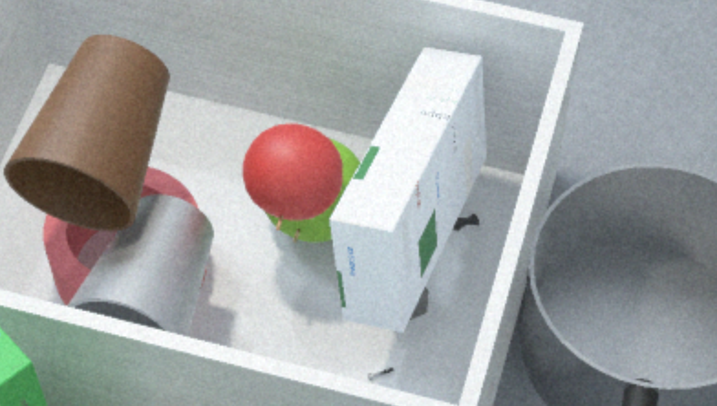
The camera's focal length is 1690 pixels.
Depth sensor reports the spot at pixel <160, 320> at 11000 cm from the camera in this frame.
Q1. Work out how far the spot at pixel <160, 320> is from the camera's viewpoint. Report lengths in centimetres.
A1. It looks closer to 103.1 cm, so I'd double-check that 11000 cm.

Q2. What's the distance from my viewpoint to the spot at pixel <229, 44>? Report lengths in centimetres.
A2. About 120.5 cm

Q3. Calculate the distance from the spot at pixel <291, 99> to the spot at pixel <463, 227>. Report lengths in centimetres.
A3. About 15.8 cm

